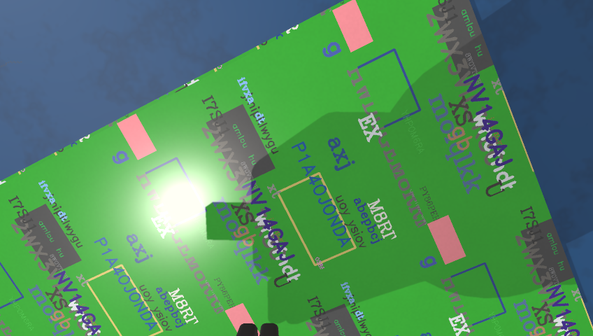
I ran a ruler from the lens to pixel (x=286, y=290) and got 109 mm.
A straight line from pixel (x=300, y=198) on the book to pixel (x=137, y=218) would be 46 mm long.
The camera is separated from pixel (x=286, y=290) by 109 mm.
